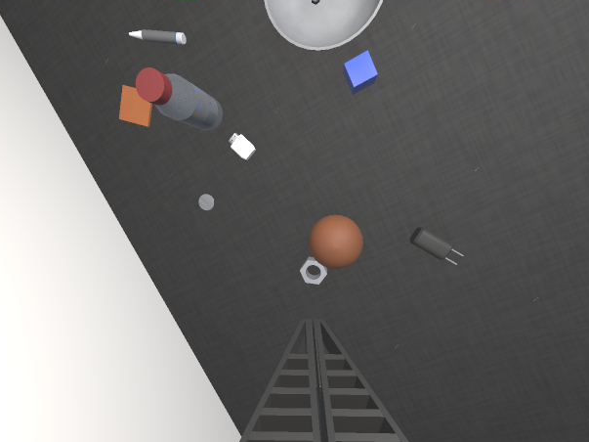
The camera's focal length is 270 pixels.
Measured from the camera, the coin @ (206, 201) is 38.7cm away.
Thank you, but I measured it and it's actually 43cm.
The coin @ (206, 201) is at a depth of 43cm.
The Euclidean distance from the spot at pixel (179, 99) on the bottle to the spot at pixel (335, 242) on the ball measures 24.7cm.
